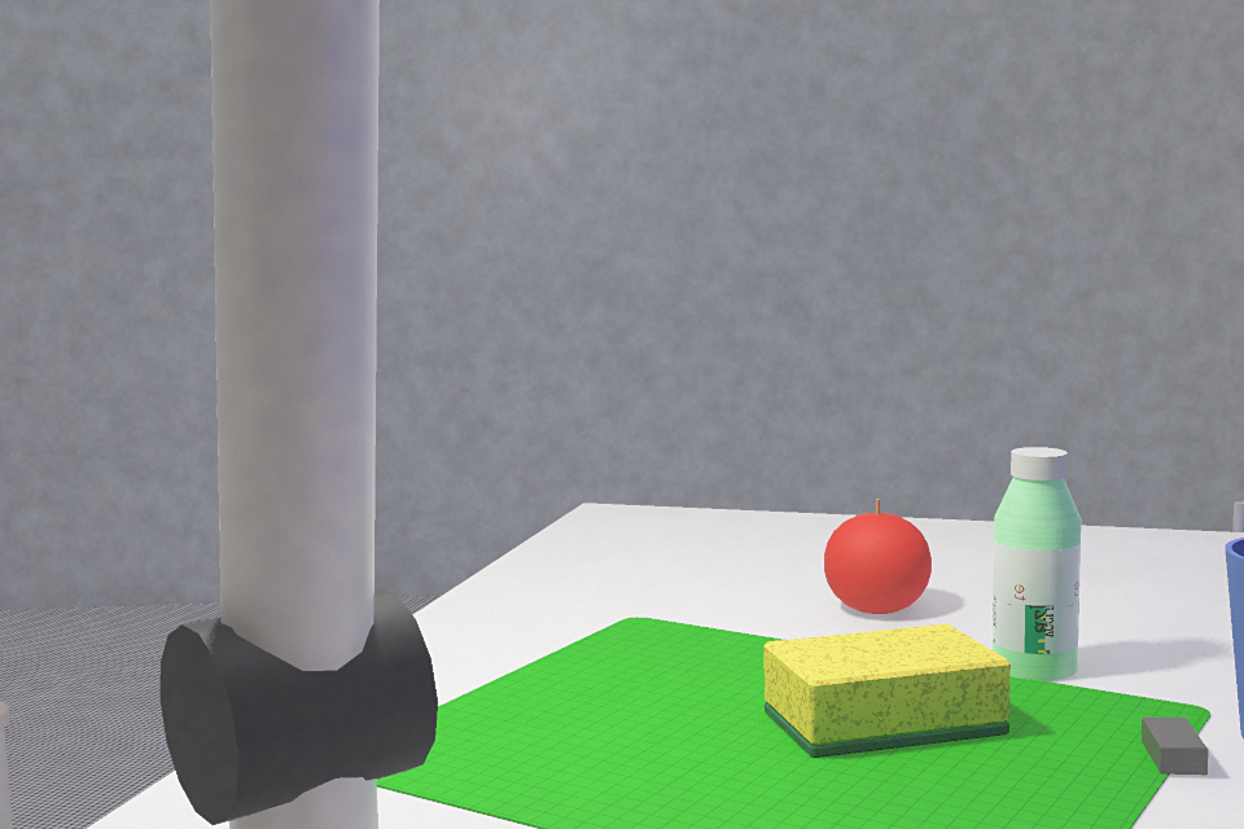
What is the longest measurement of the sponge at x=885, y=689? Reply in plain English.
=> Probably 12.3 cm.
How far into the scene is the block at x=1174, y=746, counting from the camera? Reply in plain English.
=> Around 71.2 cm.
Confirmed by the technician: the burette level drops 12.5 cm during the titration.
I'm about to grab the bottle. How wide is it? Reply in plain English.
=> It's about 4.6 cm across.
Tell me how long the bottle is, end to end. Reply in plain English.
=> close to 12.9 cm
